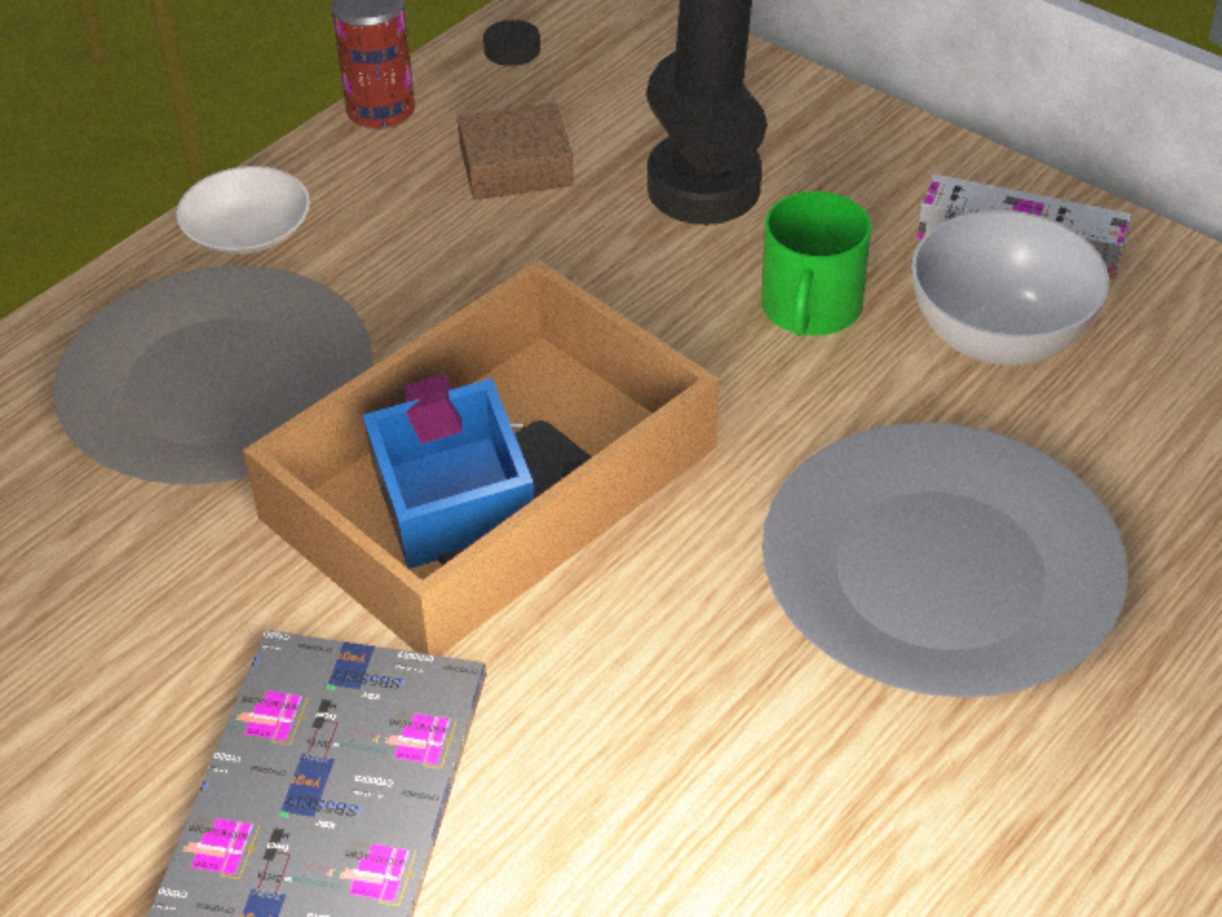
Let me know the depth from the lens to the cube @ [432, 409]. ~142 centimetres.
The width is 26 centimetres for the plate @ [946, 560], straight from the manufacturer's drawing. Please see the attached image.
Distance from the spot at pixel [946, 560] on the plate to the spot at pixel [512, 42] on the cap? ~74 centimetres.
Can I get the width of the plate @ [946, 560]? 26 centimetres.
